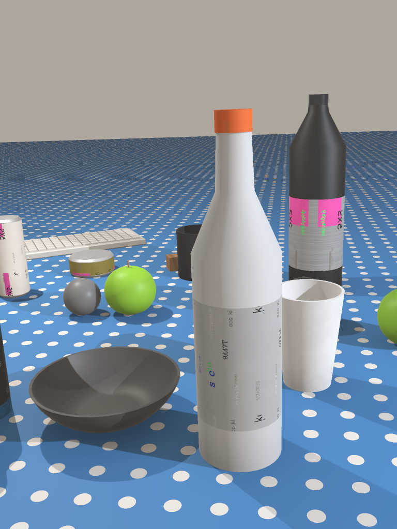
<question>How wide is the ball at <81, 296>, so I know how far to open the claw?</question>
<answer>0.055 m.</answer>
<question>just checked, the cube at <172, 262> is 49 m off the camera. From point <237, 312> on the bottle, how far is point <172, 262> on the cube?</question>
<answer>0.631 m.</answer>
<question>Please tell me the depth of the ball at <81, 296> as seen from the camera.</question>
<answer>0.84 m.</answer>
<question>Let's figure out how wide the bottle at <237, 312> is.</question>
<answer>0.073 m.</answer>
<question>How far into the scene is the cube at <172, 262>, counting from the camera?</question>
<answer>49 m can't be right. It looks like about 1.074 m.</answer>
